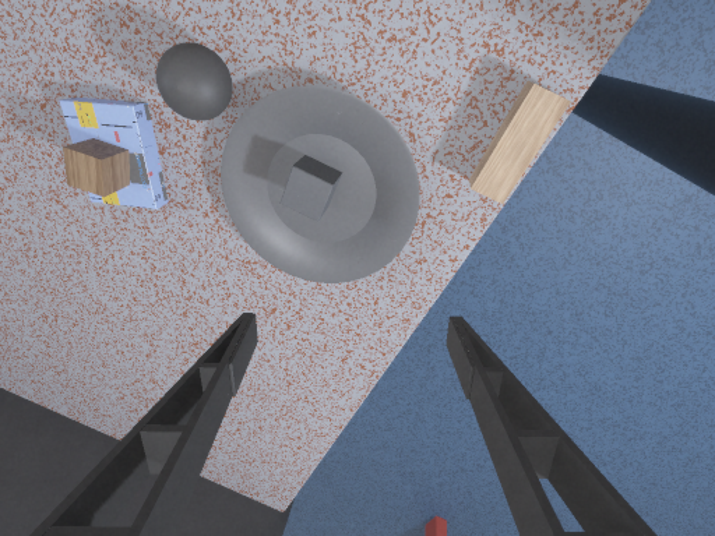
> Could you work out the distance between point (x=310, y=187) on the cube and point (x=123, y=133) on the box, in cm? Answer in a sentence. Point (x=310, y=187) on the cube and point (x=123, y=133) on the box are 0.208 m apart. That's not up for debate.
That's given as 20.8 centimeters.
